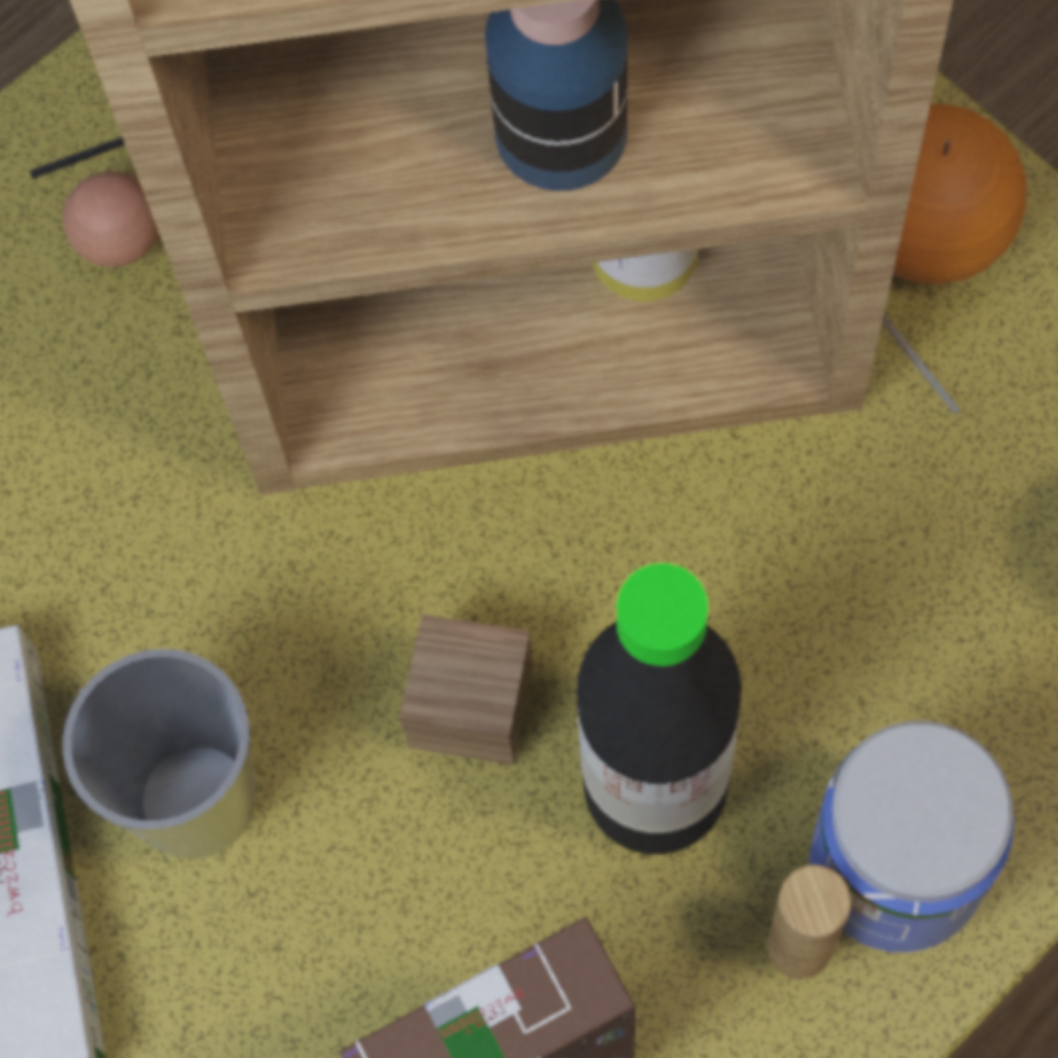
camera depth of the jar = 91.3 cm
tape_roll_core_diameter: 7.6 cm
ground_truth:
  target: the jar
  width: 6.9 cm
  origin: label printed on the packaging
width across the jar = 6.9 cm
